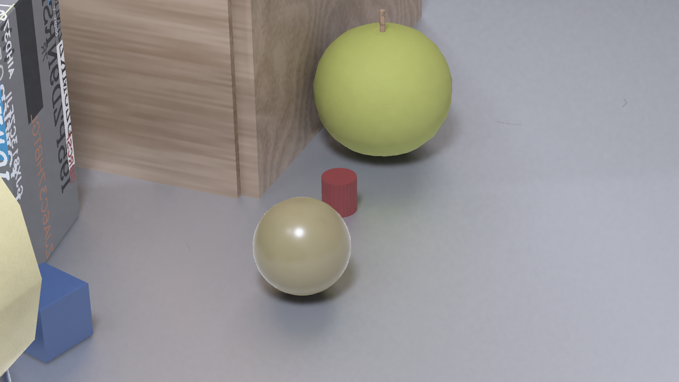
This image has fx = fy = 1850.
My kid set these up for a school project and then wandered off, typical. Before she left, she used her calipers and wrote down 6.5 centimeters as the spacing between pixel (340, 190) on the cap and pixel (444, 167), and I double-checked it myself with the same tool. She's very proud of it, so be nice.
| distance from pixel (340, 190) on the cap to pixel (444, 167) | 6.5 centimeters |
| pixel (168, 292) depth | 75.5 centimeters |
